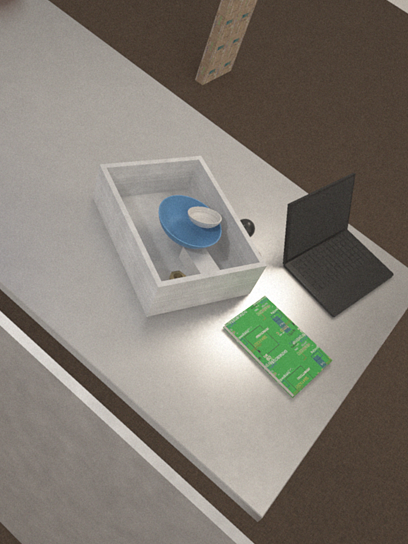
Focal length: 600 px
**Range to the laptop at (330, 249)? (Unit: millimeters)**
About 1774 millimetres

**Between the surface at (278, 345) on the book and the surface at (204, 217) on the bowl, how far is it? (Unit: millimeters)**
About 391 millimetres

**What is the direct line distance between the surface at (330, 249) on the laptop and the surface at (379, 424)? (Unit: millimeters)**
About 1021 millimetres

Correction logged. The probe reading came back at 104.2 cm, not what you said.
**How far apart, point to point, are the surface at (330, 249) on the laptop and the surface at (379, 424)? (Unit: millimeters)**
1042 millimetres

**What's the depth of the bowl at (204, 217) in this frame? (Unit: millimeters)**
About 1640 millimetres

